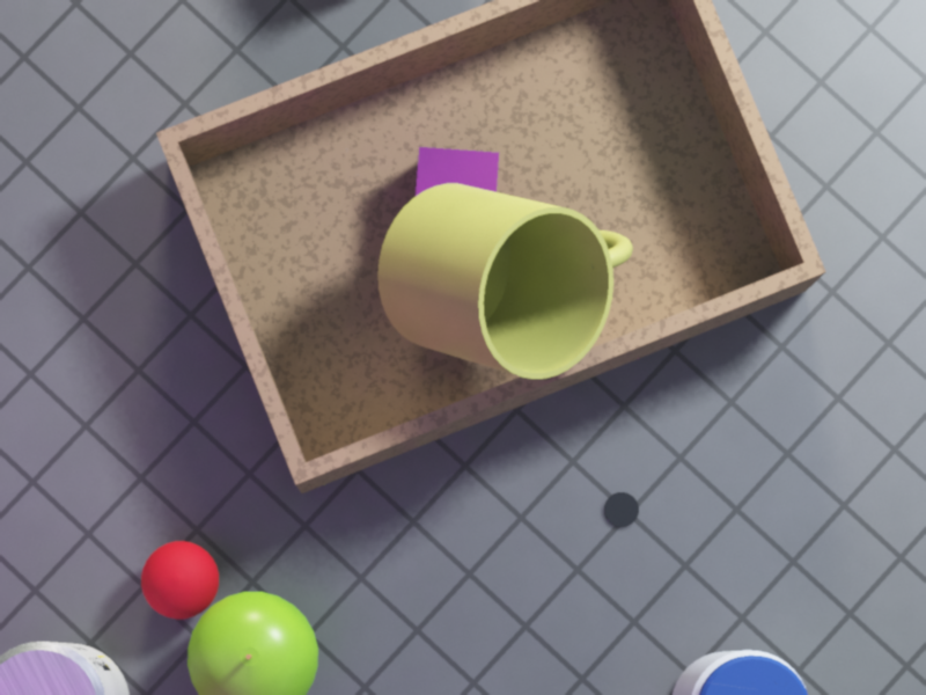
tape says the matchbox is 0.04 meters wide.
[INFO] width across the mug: 0.09 meters
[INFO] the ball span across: 0.04 meters
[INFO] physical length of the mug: 0.12 meters
